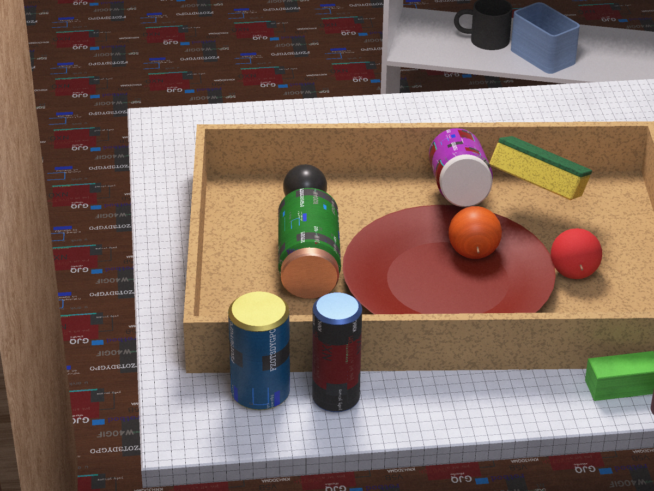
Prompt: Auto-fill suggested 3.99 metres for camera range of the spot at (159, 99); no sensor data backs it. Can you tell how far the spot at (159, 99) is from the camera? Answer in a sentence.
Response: The distance from the camera to the spot at (159, 99) is 3.61 metres.

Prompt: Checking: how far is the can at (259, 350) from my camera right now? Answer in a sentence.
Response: The can at (259, 350) has a depth from the camera of 1.76 metres.

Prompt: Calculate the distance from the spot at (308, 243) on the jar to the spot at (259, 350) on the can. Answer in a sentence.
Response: A straight line from the spot at (308, 243) on the jar to the spot at (259, 350) on the can would be 0.21 metres long.

